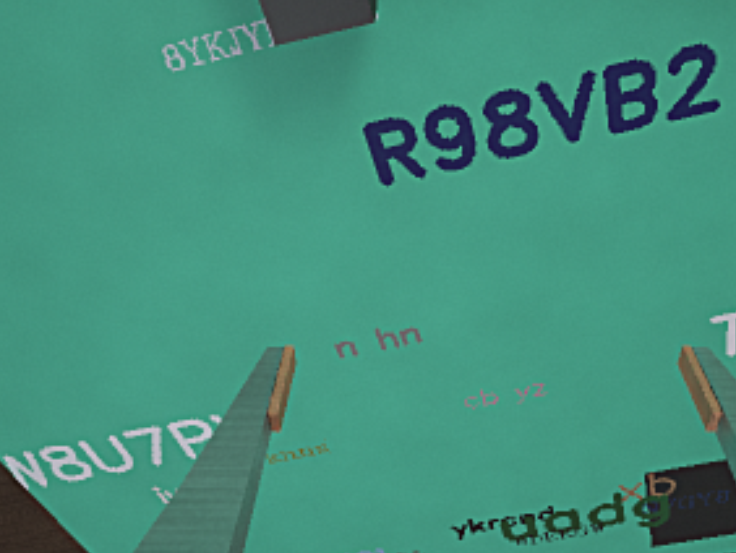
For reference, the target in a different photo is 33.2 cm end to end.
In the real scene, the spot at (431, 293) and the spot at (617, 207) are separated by 6.4 cm, point to point.
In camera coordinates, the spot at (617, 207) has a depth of 19.7 cm.
